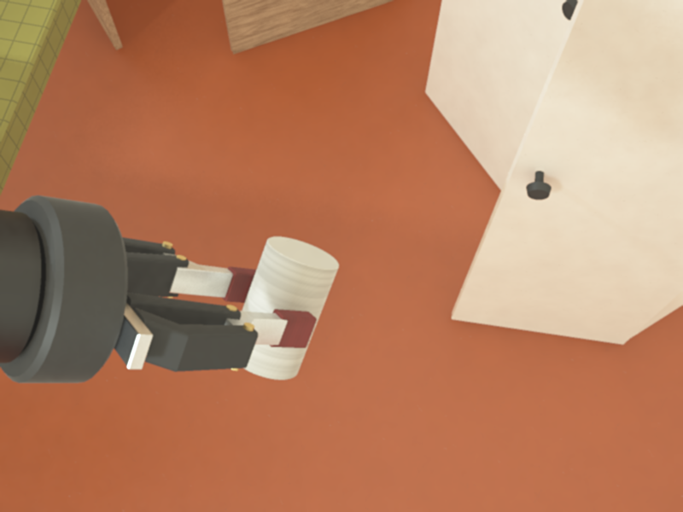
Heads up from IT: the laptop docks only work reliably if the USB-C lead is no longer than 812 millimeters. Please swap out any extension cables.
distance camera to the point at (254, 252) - 1424 millimeters
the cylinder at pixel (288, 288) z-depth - 364 millimeters
